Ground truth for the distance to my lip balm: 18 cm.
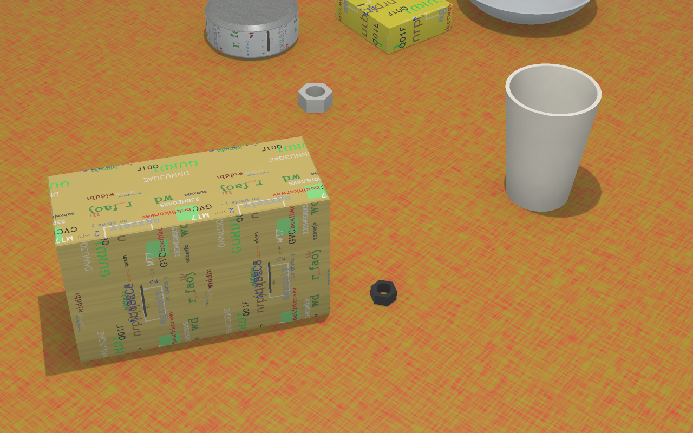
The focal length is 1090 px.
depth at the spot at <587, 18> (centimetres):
105
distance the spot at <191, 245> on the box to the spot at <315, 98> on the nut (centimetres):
28.3
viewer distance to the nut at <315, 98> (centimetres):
91.6
